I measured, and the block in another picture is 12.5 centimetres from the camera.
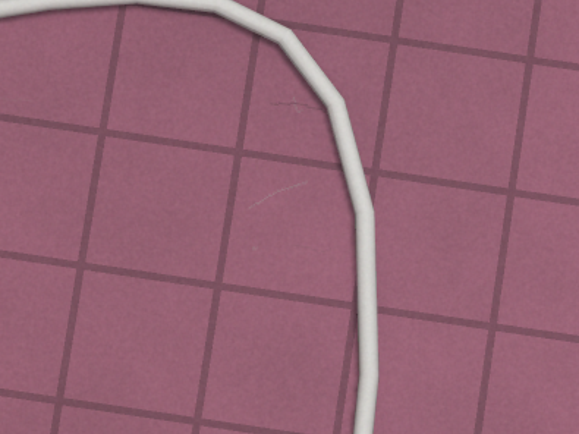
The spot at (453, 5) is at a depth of 63.7 centimetres.
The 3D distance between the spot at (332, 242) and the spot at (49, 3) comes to 5.8 centimetres.
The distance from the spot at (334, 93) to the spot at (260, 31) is 1.5 centimetres.
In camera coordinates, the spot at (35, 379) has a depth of 62.4 centimetres.
